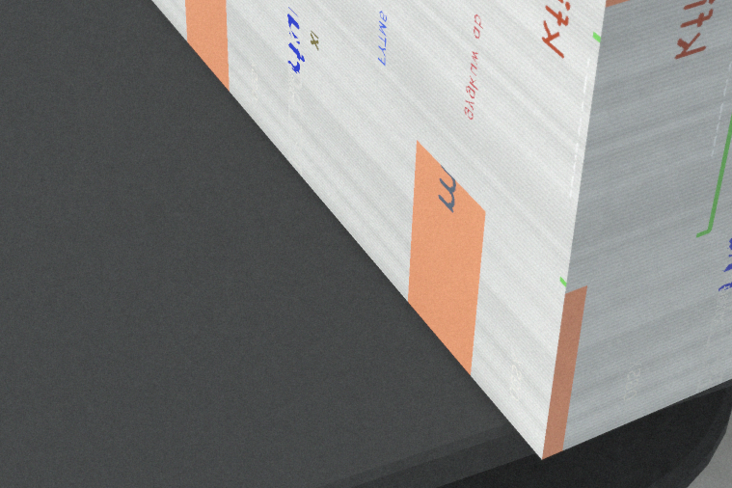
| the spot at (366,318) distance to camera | 233 mm |
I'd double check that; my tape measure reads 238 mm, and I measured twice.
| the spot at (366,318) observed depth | 238 mm |
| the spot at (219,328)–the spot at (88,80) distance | 69 mm |
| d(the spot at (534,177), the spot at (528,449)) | 49 mm |
